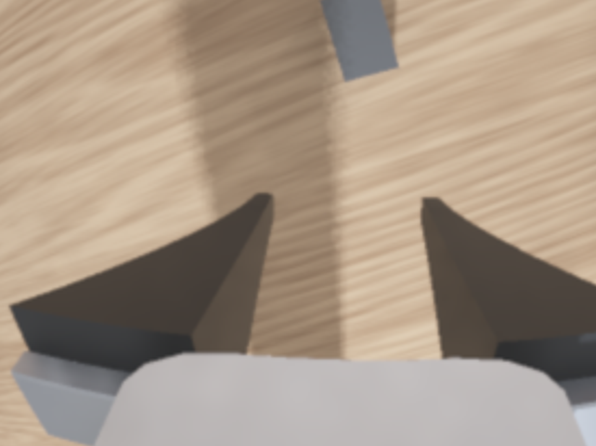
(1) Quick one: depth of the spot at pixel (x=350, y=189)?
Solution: ~25.8 centimetres
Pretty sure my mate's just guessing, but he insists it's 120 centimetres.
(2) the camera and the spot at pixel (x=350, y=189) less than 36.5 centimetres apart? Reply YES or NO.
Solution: YES
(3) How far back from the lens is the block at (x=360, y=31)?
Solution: ~18.5 centimetres
